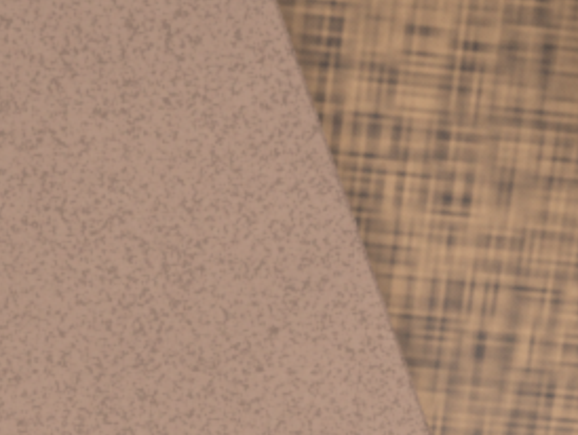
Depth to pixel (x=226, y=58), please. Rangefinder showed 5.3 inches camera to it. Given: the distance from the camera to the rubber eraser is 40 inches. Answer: It's 5.3 inches away.
